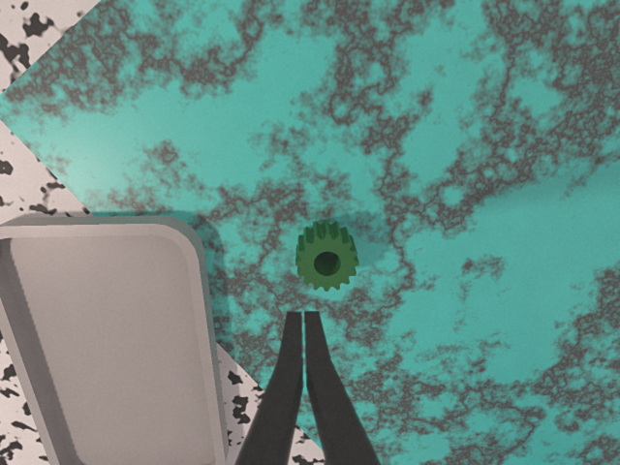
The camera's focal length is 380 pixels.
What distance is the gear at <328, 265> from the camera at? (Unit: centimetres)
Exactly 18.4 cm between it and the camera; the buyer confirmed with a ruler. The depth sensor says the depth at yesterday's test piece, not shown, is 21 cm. 18.4cm
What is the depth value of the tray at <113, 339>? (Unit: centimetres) 20.6cm
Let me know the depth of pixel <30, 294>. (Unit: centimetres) 19.5cm
